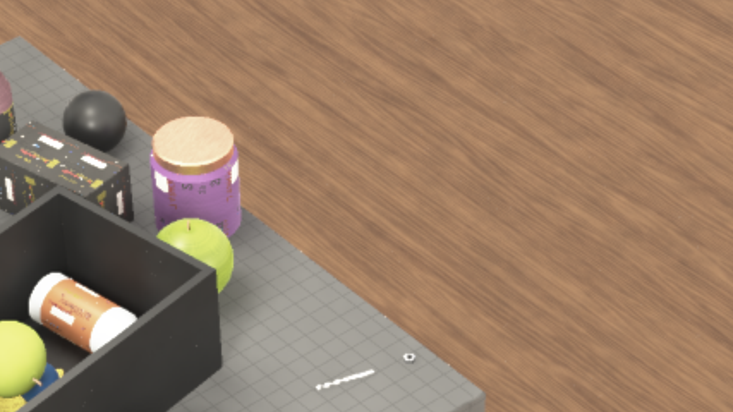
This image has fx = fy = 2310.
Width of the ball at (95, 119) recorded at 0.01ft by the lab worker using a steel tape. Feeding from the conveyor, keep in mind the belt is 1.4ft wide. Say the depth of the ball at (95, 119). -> 7.8ft, roughly.
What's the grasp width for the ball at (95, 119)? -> It looks closer to 0.2ft, so I'd double-check that 0.01ft.
